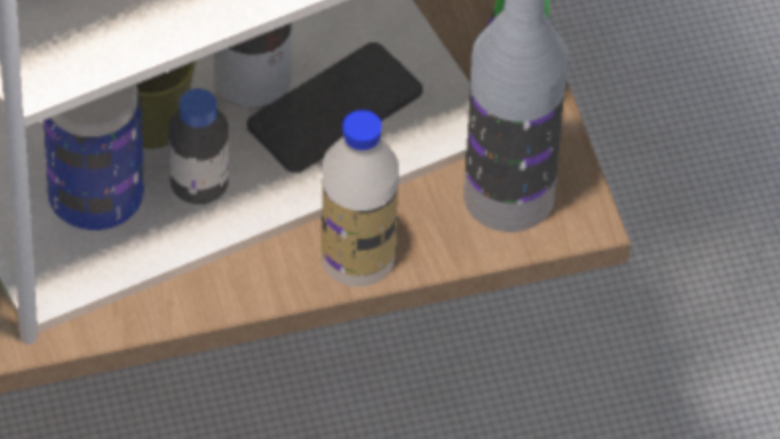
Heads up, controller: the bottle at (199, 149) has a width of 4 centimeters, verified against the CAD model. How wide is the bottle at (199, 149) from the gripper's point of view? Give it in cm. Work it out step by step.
Physical span ≈ 4.0 cm (your figure)
Answer: 4.0 cm
